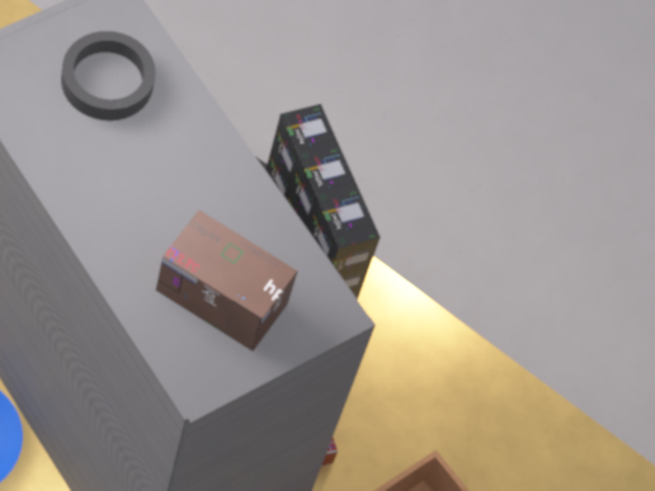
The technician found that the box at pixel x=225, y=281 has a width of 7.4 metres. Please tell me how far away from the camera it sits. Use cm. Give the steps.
7.4 metres can't be right, so I'll go by the picture.
True span ≈ 13.1 cm
Opposite edges: (170, 246), (279, 314)
Apparent span = √((279 - 170)² + (314 - 246)²) = 128 px
Focal length ≈ 2340 px
Depth = focal length · true span / apparent span = 2340 · 13.1 / 128 = 239.5 cm
